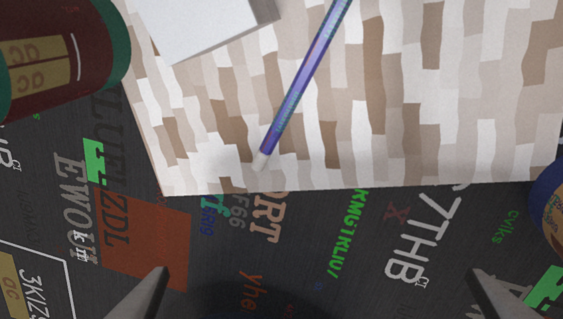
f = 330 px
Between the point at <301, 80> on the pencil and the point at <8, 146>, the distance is 211 mm.
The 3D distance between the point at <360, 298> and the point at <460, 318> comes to 63 mm.
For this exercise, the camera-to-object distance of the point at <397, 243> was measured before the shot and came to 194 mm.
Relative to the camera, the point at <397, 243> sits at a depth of 194 mm.
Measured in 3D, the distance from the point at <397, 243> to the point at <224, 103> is 130 mm.
